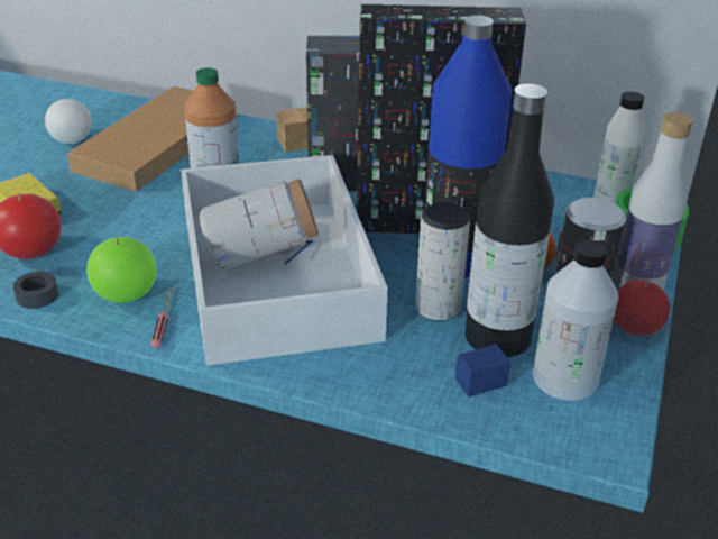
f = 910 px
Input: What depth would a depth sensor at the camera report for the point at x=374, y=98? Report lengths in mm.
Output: 1092 mm.
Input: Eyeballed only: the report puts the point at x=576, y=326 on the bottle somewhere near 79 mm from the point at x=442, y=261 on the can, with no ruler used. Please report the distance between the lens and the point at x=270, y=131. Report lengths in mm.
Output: 1432 mm.
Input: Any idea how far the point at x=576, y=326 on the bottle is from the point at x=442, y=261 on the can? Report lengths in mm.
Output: 173 mm.
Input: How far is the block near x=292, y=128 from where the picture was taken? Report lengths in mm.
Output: 1360 mm.
